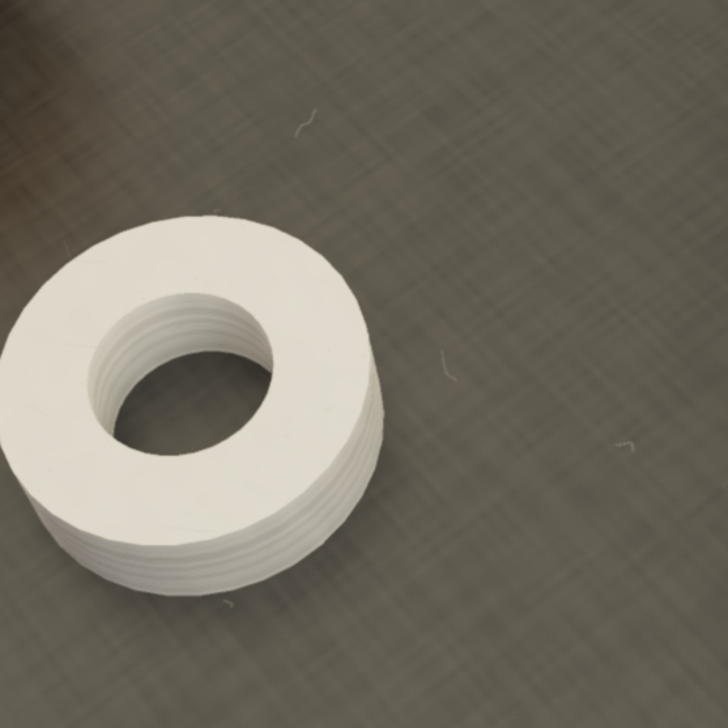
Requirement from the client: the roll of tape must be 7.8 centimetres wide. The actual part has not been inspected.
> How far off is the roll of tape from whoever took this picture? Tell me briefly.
31.8 centimetres or so.
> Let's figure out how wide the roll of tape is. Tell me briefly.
6.2 centimetres wide.
